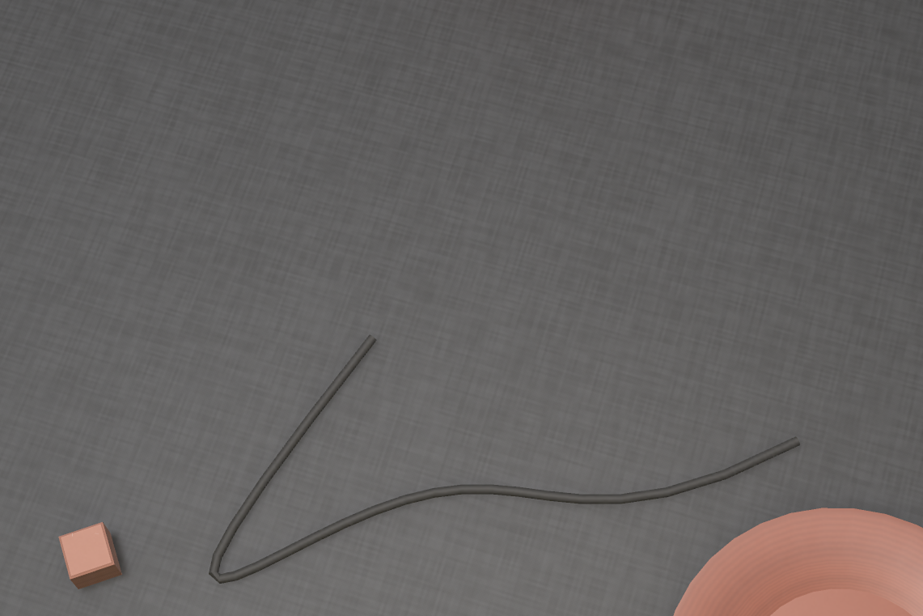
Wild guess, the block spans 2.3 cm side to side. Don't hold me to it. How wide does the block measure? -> 3 cm
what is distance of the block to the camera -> 109.3 cm
